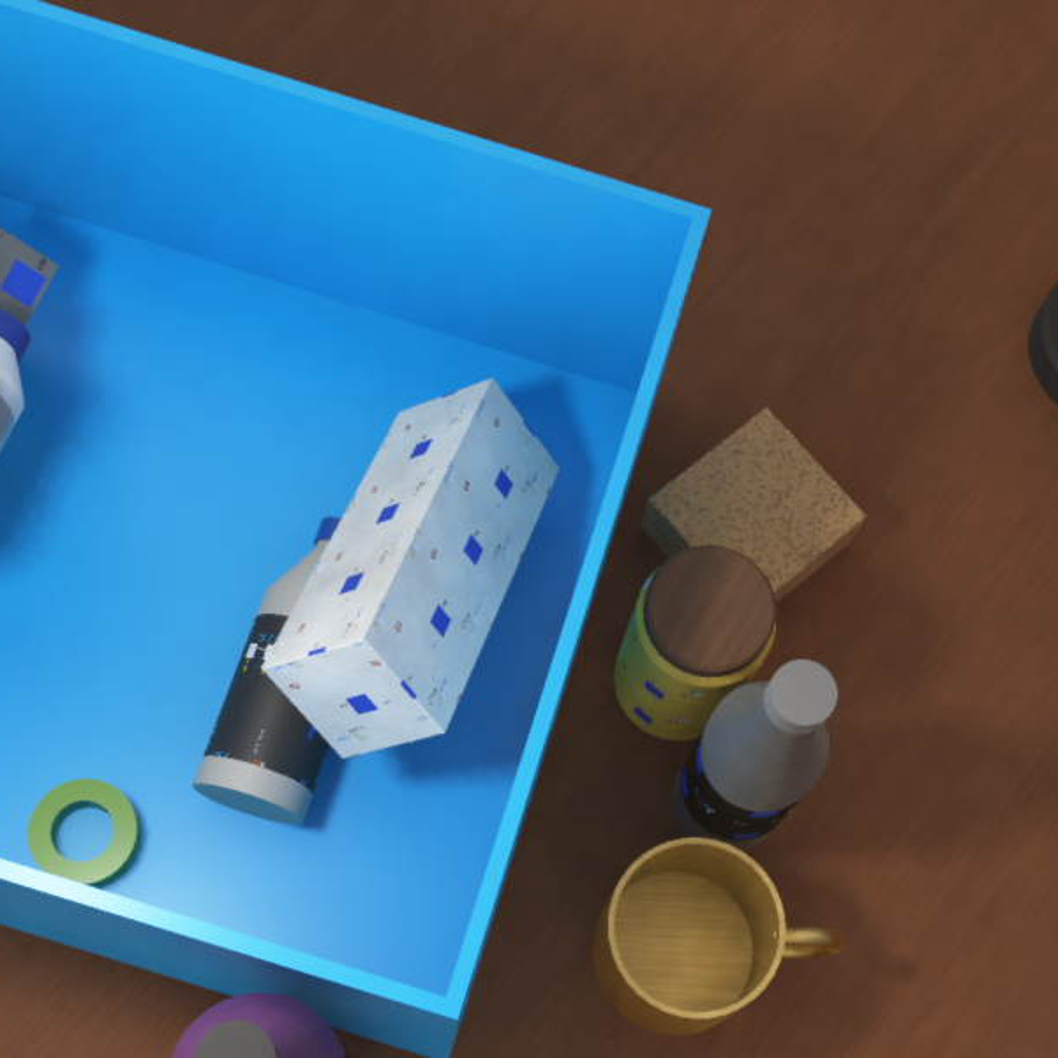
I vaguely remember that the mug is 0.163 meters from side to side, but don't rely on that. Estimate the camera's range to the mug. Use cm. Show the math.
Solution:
Physical size: about 10.4 cm
Endpoints: (602, 985), (773, 883)
Size in pixels = sqrt((773 - 602)^2 + (985 - 883)^2) = 199 px
Focal length: about 2000 px
Depth = focal length * physical size / size in pixels = 2000 * 10.4 / 199 = 104.5 cm
